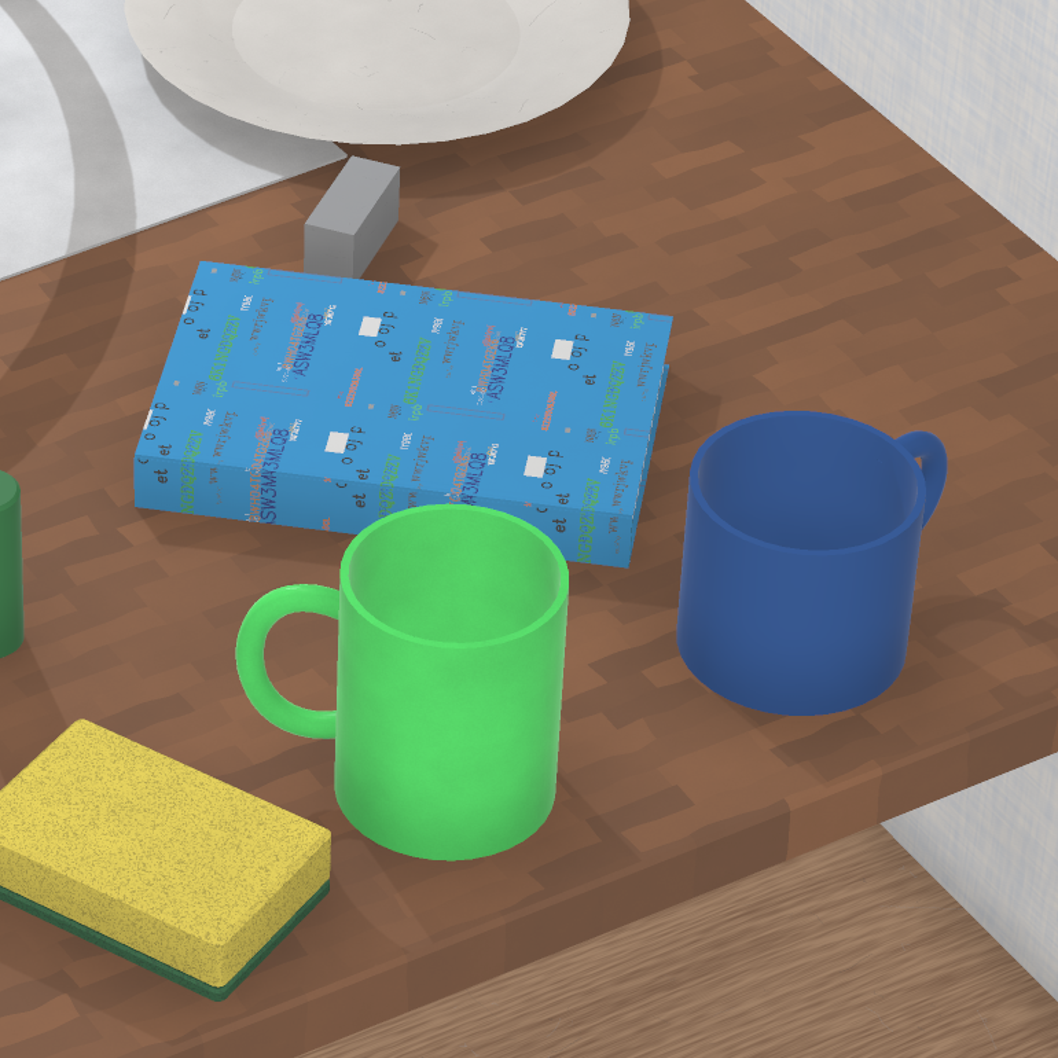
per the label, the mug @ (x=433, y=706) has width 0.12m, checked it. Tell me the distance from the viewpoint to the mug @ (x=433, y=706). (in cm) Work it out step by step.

True size = 12.0 cm (given)
Opposite edges: (237, 668), (561, 689)
Size in the image = sqrt((561 - 237)**2 + (689 - 668)**2) = 325 px
Focal length ~ 4800 px
Depth = focal length * true size / size in the image = 4800 * 12.0 / 325 = 177.2 cm
